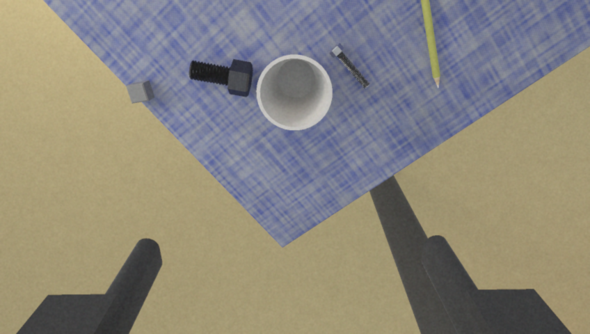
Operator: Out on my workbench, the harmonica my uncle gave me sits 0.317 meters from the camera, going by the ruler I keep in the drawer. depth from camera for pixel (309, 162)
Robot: 0.421 meters
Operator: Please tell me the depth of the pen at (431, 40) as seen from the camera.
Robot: 0.358 meters
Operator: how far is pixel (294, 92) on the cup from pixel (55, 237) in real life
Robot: 1.354 meters
